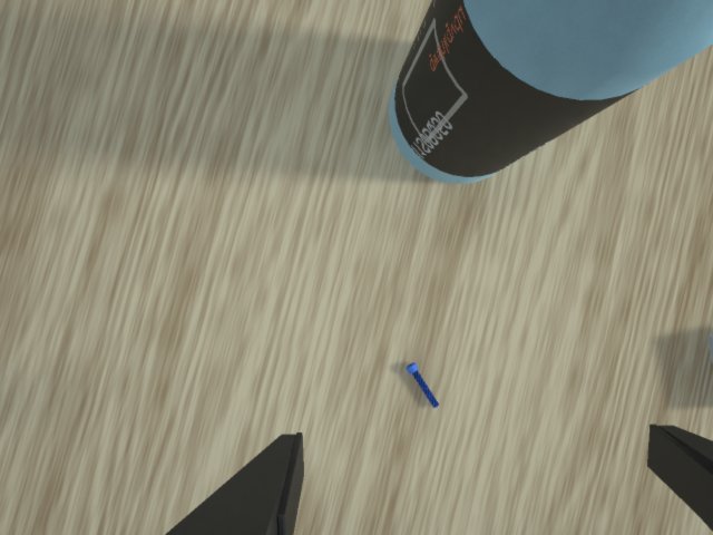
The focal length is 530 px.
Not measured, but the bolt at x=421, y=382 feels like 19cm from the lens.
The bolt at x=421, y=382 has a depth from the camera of 21.6cm.
